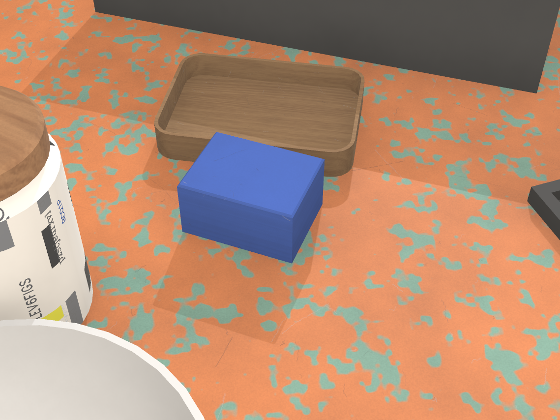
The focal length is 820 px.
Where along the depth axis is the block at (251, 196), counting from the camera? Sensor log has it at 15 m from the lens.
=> It looks closer to 15.1 inches, so I'd double-check that 15 m.
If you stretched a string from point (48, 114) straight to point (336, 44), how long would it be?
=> about 7.2 inches
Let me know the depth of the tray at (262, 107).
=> about 19 inches
